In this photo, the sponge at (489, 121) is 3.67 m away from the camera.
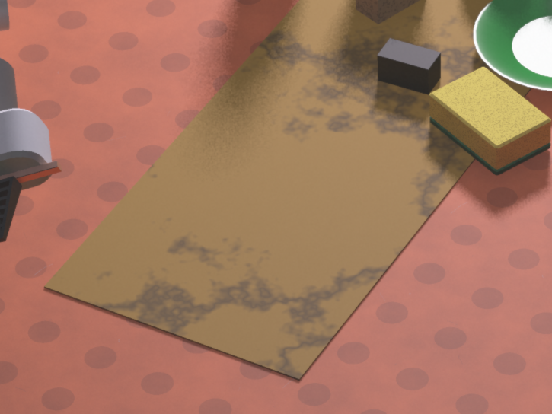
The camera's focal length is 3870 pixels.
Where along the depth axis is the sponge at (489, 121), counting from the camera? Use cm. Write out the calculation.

Depth ≈ 367.0 cm (from the question)
No estimate is needed, so the answer is 367.0 cm.
